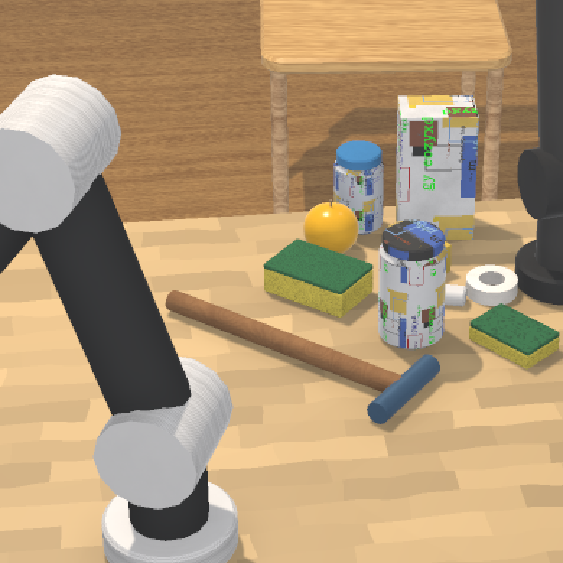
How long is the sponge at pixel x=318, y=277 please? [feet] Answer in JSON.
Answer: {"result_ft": 0.4}
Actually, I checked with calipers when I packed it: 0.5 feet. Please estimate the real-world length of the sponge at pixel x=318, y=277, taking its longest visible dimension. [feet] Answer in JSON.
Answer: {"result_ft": 0.5}
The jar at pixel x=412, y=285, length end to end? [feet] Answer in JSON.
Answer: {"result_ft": 0.6}
